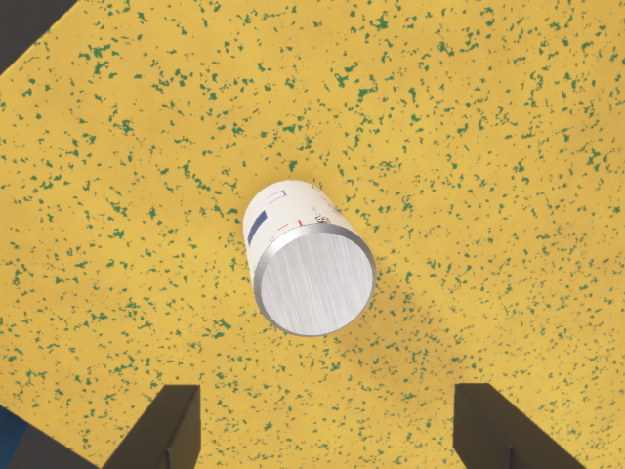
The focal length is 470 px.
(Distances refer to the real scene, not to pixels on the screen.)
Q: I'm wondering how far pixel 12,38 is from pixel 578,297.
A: around 1095 mm
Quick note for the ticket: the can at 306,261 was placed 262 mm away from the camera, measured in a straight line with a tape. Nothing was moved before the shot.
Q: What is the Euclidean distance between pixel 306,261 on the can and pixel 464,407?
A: around 155 mm
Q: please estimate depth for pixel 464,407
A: around 114 mm
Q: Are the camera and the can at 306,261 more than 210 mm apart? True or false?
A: true
